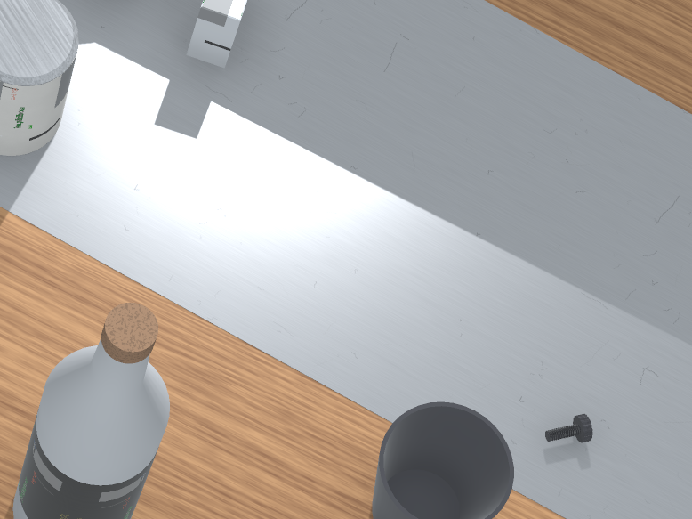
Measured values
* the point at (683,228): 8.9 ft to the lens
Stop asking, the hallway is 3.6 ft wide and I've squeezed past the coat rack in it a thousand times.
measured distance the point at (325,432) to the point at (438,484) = 0.4 ft
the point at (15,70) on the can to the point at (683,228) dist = 2.2 ft
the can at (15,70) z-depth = 8.1 ft
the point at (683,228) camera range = 8.9 ft
